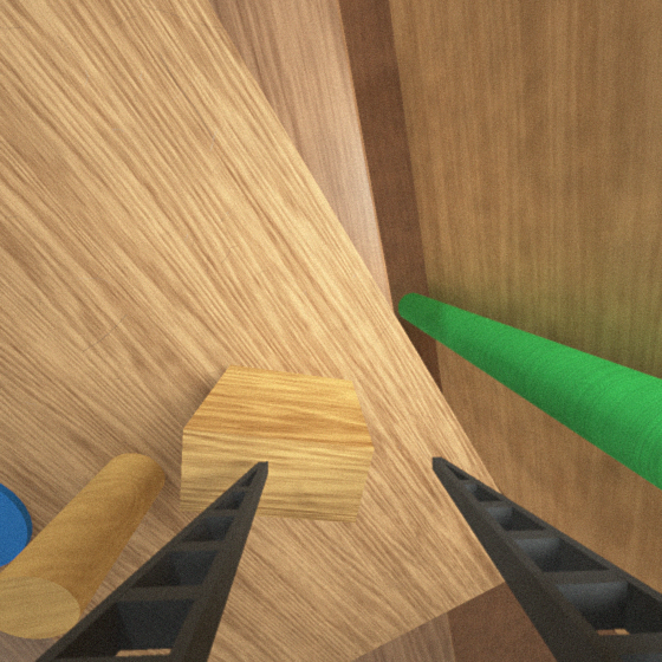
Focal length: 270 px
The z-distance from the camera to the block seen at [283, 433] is 4.9 inches.
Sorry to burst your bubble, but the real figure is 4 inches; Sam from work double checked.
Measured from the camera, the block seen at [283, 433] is 4 inches away.
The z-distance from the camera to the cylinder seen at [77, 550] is 4.4 inches.
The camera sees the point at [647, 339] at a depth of 9.6 inches.
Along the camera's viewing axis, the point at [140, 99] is 4.5 inches out.
